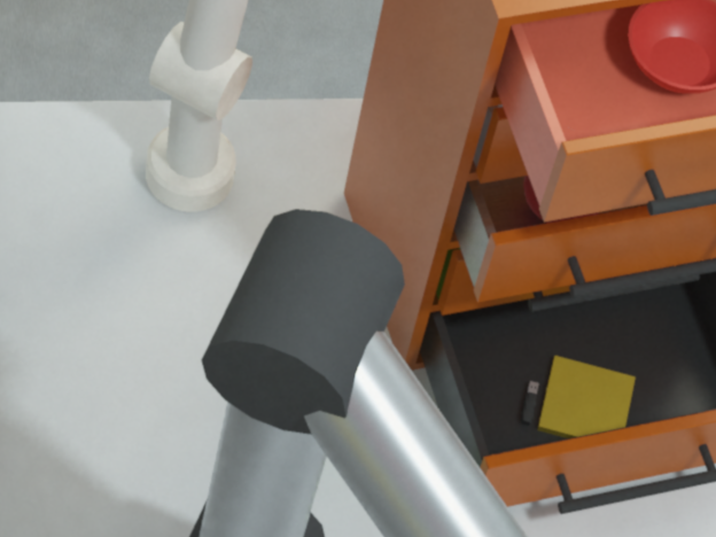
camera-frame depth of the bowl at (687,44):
1.92 m
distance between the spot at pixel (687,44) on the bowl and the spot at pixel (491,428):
0.45 m
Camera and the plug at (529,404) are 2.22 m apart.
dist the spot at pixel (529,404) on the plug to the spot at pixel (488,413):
0.04 m
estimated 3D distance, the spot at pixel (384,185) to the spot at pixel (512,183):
0.14 m
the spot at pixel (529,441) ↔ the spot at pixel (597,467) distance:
0.08 m
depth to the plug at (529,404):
2.22 m
